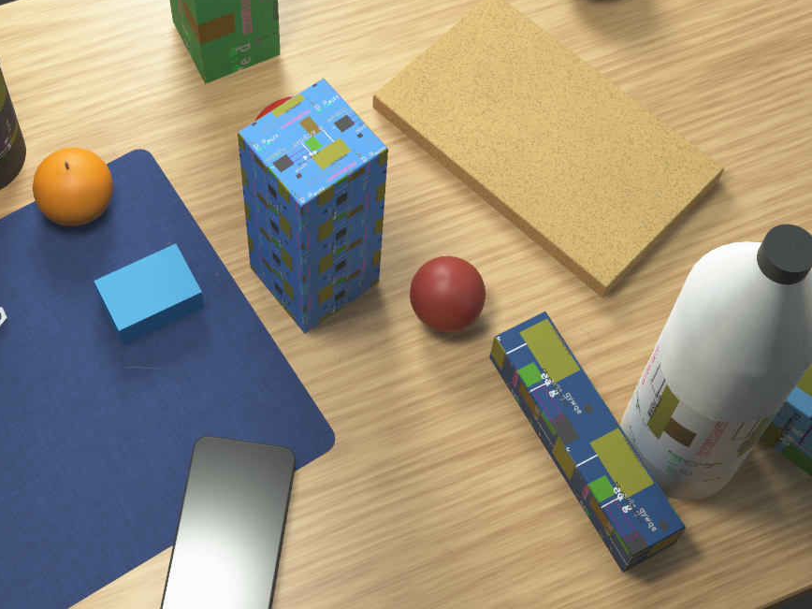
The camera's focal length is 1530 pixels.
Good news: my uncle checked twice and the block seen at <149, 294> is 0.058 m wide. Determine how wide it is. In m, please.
0.058 m
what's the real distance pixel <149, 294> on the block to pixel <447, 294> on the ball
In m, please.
0.189 m
